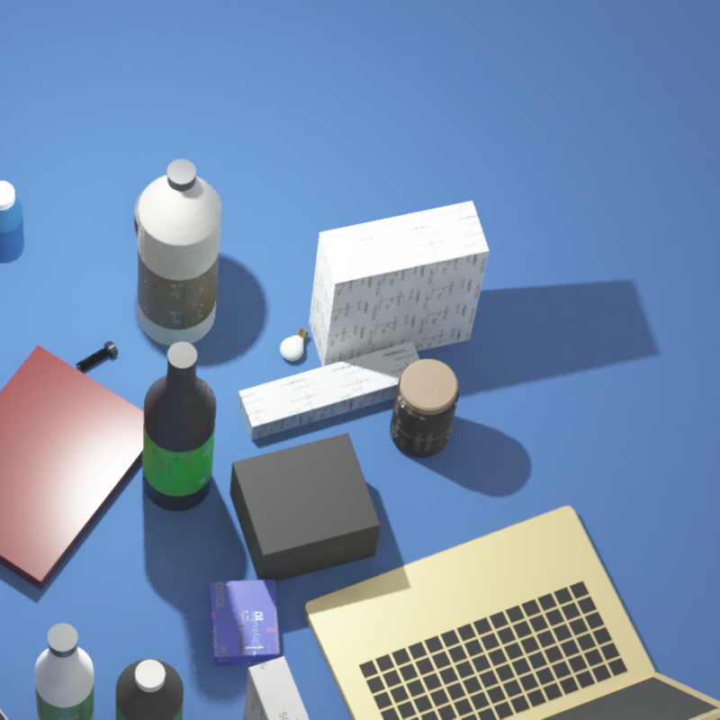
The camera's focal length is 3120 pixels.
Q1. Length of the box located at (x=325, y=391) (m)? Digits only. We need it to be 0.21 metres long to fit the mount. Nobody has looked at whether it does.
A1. 0.19

